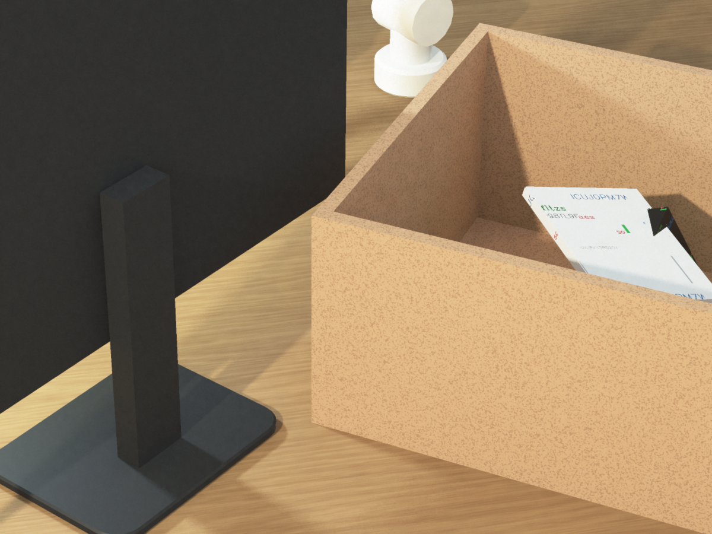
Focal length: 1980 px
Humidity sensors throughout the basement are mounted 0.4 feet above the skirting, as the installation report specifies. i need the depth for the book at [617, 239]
The camera is 5.9 feet from the book at [617, 239].
